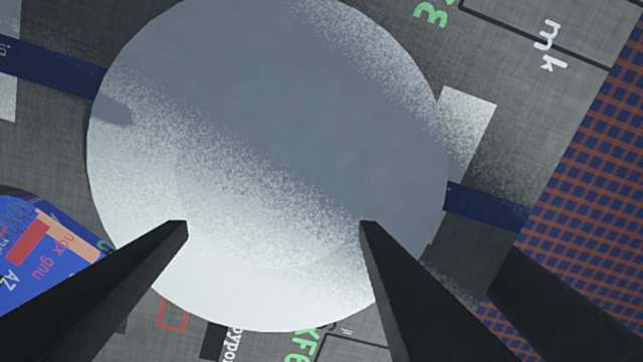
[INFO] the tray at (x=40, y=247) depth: 22.9cm.
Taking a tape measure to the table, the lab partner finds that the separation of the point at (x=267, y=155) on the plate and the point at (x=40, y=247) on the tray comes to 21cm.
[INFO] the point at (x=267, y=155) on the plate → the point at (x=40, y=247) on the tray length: 21cm.
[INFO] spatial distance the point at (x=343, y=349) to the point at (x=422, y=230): 15.2cm.
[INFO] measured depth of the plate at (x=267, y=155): 23.2cm.
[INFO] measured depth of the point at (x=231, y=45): 20.3cm.
